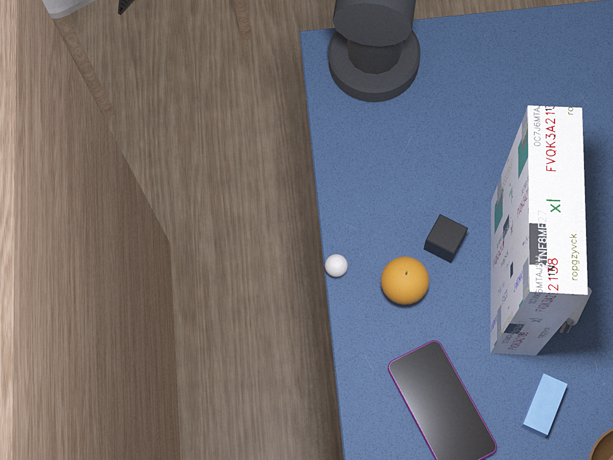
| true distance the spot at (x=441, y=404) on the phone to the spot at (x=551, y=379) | 5.4 inches |
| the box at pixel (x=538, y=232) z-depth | 38 inches |
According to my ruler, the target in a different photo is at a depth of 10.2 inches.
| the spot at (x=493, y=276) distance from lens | 47.6 inches |
